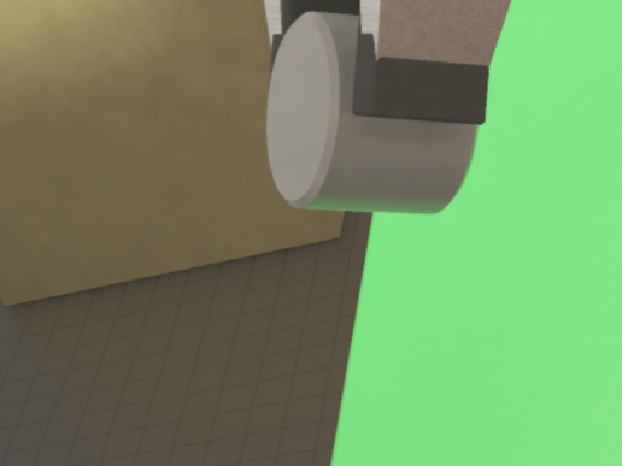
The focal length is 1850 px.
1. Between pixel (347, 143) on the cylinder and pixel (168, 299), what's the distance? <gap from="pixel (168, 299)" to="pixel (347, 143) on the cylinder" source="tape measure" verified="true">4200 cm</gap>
About 215 cm, going by the photo. Is 4200 cm a typo?
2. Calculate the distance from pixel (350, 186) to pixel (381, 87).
~1.9 cm
